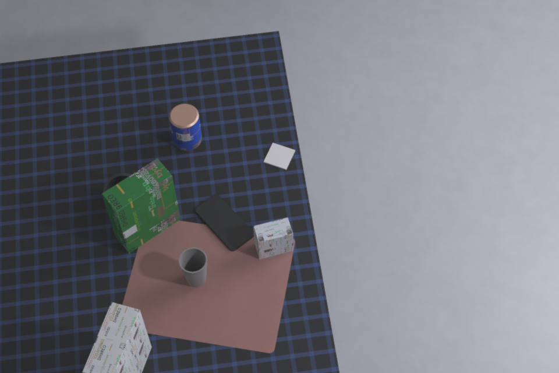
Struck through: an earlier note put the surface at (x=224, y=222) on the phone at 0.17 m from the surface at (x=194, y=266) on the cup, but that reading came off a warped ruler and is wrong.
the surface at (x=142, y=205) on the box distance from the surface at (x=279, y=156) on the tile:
0.42 m
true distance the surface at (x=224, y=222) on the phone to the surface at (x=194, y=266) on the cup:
0.14 m
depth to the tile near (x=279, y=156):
2.58 m
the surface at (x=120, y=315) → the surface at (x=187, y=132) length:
0.57 m
